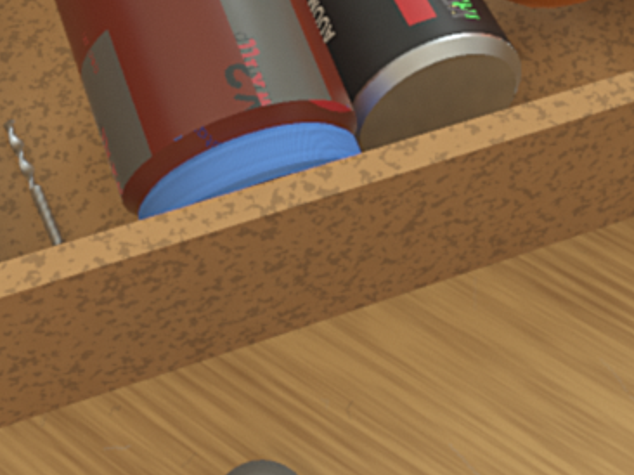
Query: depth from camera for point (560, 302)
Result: ~34.4 centimetres.
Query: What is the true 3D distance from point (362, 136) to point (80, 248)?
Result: ~11 centimetres.
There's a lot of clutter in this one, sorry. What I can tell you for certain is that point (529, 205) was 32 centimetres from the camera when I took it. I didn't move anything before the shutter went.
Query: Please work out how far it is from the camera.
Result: 32 centimetres.
